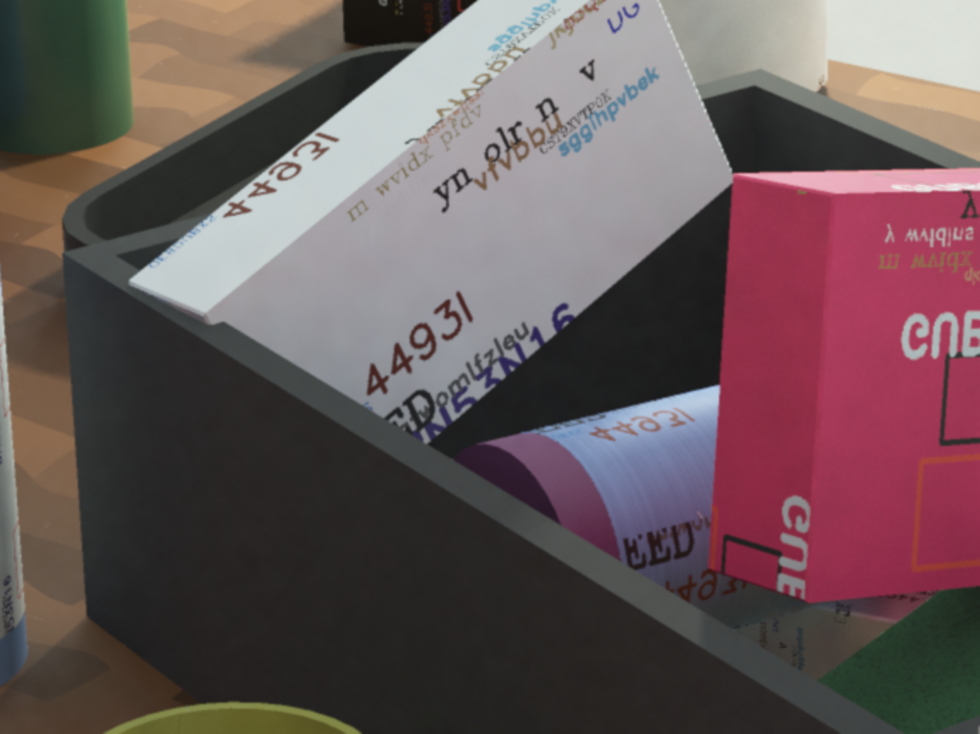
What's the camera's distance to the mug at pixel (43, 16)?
Roughly 154.1cm

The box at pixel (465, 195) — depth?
Roughly 113.9cm

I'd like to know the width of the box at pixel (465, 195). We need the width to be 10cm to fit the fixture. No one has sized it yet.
Roughly 9.2cm

